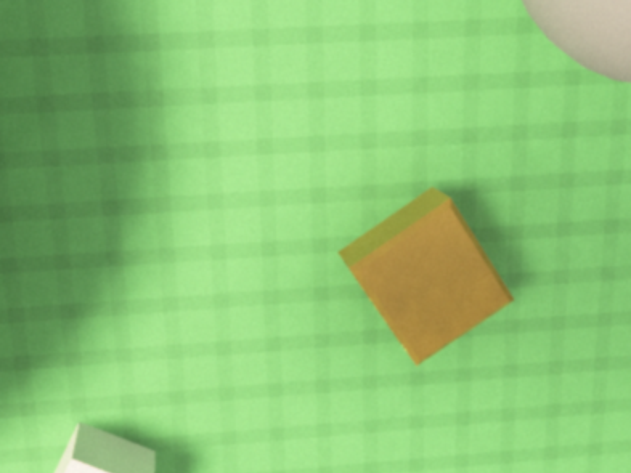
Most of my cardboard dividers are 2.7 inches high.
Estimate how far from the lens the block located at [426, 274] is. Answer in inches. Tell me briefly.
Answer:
Looks like 8.4 inches.
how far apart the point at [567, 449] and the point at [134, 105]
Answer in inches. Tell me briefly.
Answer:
Looks like 5.8 inches.
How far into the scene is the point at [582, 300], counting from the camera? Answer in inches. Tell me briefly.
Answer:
I'd say 9.5 inches.
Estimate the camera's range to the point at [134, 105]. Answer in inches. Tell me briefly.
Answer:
The point at [134, 105] sits about 8.3 inches away.
